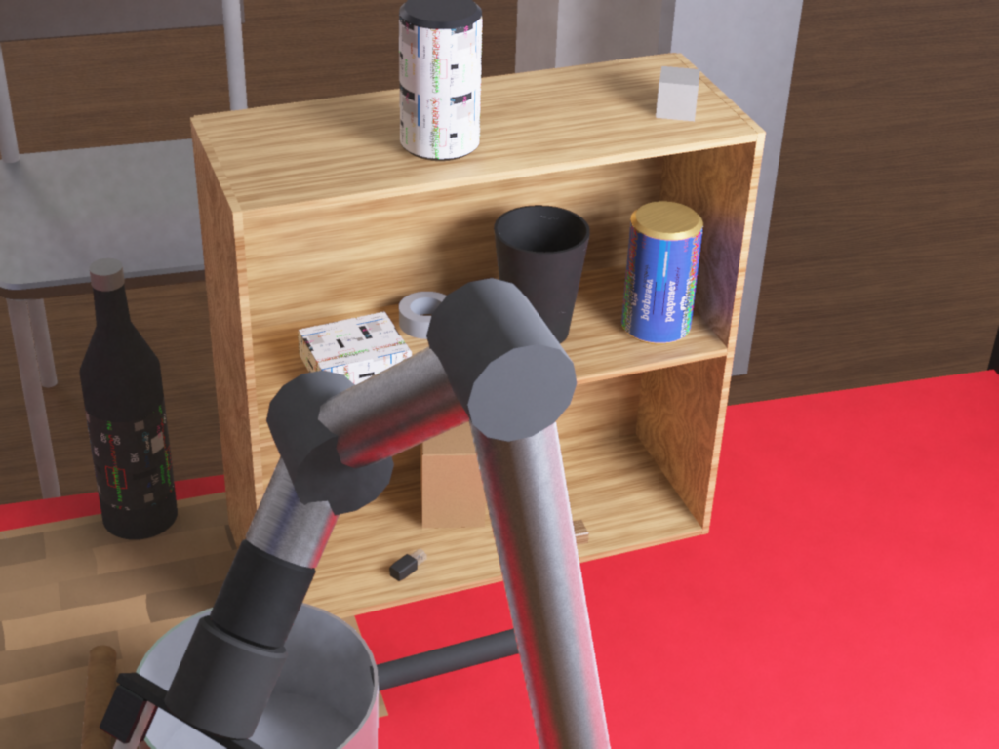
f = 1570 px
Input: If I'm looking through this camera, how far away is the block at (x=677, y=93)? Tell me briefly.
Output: It's roughly 1.35 metres from the lens.
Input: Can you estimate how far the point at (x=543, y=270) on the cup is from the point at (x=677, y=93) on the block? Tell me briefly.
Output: Estimated: 0.2 metres.
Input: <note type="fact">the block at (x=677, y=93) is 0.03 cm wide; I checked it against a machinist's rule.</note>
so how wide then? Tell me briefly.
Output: It looks closer to 0.03 metres, so I'd double-check that 0.03 cm.
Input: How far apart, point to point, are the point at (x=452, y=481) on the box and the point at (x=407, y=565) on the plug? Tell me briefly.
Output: ~0.1 metres
